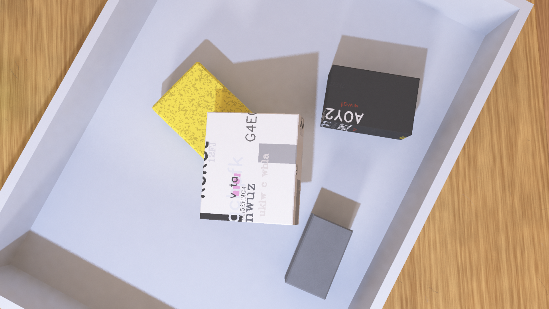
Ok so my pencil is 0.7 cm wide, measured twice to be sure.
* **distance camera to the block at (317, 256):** 45 cm.
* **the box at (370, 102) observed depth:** 45.4 cm.
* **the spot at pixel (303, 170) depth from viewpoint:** 49 cm.
